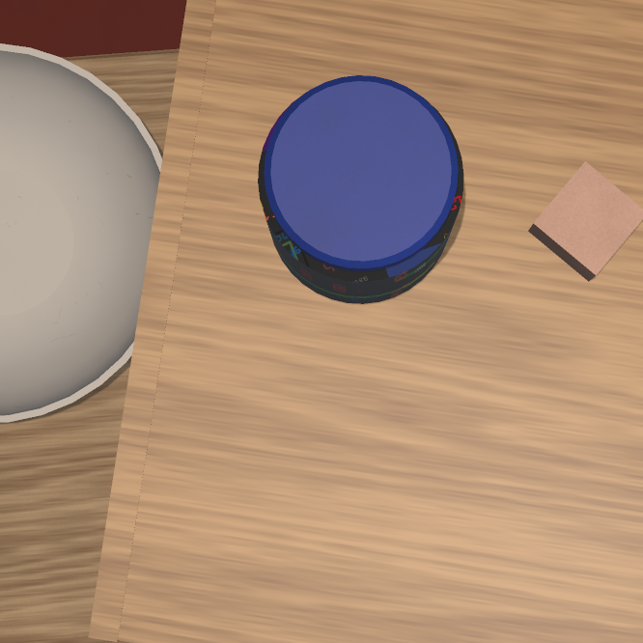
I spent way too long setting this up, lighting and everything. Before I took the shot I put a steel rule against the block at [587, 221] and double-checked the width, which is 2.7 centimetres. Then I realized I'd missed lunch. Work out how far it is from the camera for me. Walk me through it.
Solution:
Actual span = 2.7 cm (your figure)
Endpoints: (556, 195), (618, 247)
Apparent span = sqrt((618 - 556)^2 + (247 - 195)^2) = 81 px
Focal length: about 2660 px
Distance = focal length * actual span / apparent span = 2660 * 2.7 / 81 = 88.7 cm
